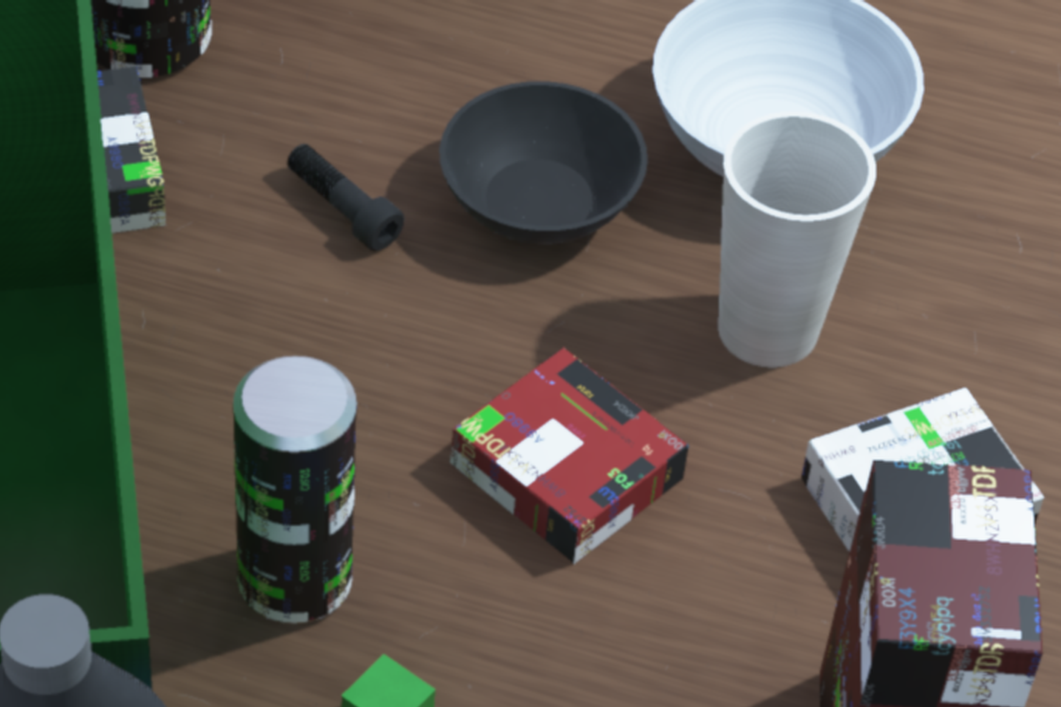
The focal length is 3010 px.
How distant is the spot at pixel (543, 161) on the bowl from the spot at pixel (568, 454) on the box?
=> 0.21 meters
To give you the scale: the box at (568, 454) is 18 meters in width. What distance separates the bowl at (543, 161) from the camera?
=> 1.55 meters
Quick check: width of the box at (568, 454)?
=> 18 meters can't be right. It looks like about 0.09 meters.
